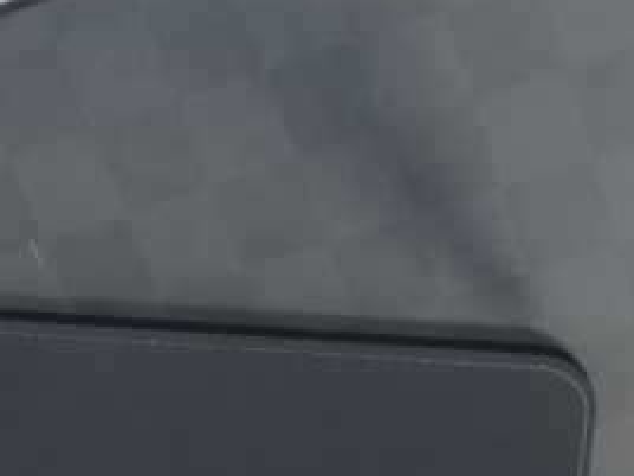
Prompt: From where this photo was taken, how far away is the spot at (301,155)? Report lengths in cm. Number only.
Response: 19.8

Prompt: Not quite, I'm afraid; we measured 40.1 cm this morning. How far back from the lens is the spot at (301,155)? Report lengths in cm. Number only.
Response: 40.1

